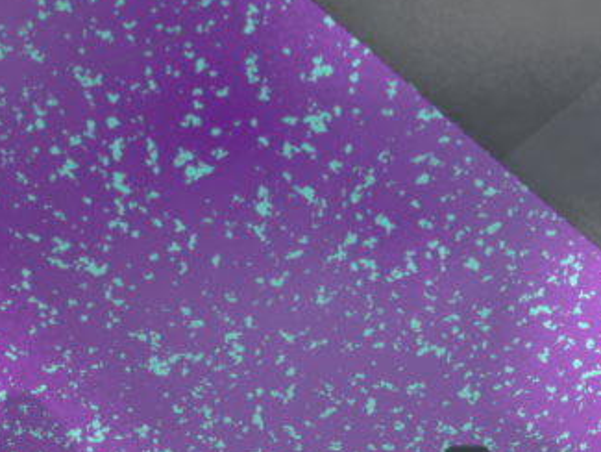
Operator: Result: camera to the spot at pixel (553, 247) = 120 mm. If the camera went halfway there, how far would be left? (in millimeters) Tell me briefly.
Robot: It works out to 60 mm.
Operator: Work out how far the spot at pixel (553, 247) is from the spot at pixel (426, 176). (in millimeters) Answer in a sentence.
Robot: From the spot at pixel (553, 247) to the spot at pixel (426, 176) it is 22 mm.
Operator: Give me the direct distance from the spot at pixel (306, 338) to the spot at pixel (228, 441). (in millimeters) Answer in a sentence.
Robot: The segment joining the spot at pixel (306, 338) and the spot at pixel (228, 441) has a length of 24 mm.
